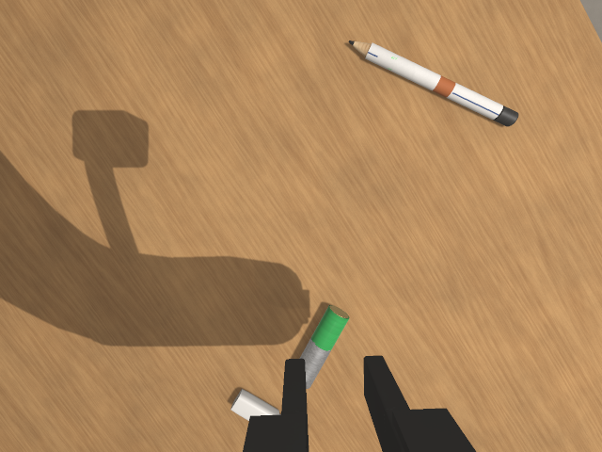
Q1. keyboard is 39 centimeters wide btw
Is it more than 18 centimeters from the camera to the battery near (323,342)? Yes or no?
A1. yes

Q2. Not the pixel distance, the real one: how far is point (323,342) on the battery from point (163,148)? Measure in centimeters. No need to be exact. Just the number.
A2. 19

